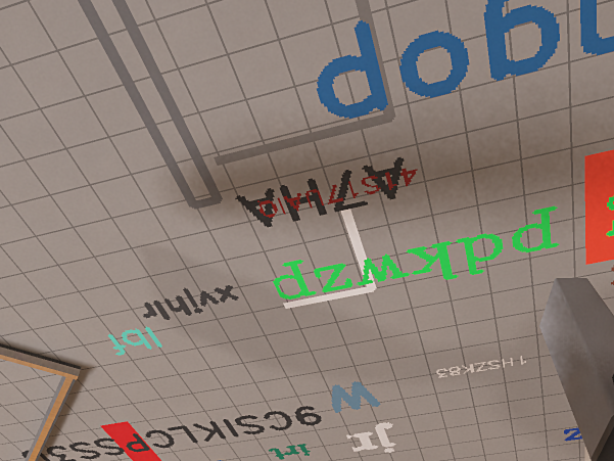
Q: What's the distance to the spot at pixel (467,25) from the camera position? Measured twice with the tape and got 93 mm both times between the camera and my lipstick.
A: Roughly 110 mm from the viewpoint.
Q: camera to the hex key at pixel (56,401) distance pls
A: About 180 mm.
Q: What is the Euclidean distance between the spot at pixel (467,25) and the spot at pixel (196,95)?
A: ~49 mm
